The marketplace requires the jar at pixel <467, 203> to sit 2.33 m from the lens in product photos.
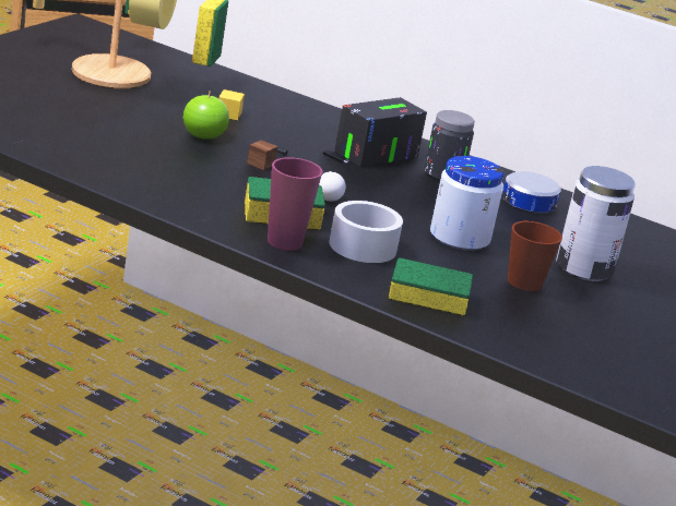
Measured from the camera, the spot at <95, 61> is 2.51 m away.
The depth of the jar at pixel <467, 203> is 2.08 m.
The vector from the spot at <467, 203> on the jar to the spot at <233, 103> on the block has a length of 0.5 m.
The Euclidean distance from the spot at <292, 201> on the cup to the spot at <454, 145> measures 0.4 m.
